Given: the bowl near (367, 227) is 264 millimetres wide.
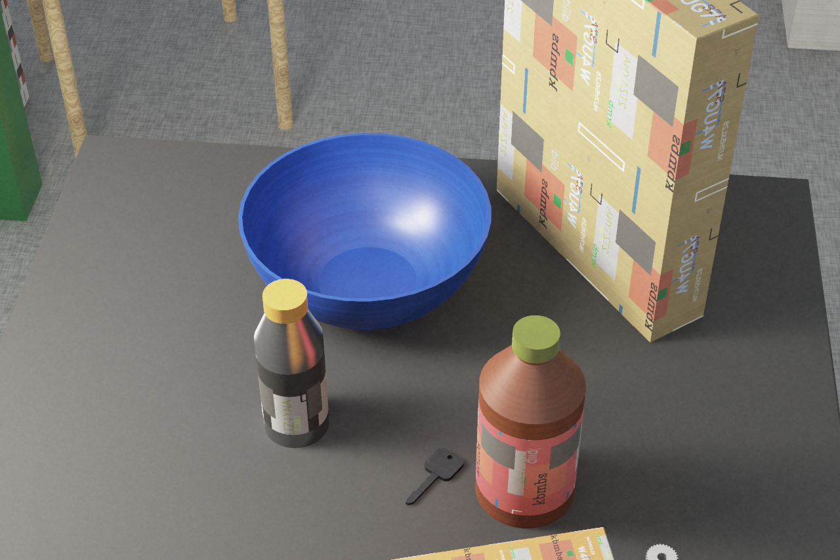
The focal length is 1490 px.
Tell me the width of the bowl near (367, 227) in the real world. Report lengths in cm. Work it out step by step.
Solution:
Real size ≈ 26.4 cm (as stated)
There's nothing to calculate: the width is 26.4 cm.
